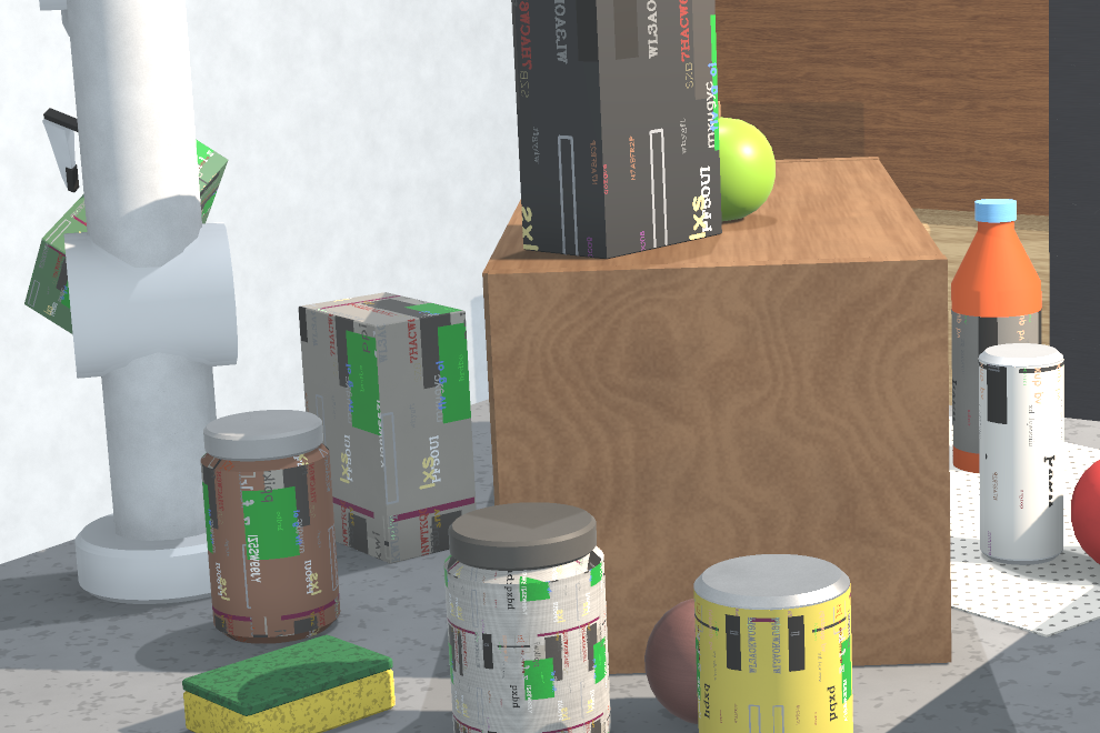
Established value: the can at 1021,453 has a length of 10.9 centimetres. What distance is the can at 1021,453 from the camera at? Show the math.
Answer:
True span = 10.9 cm (from the question)
Opposite edges: (1021, 343), (1021, 564)
Span in the image = 564 - 343 = 221 px
Focal length ≈ 2240 px
Distance from the camera = focal length × true span / span in the image = 2240 × 10.9 / 221 = 110.5 cm
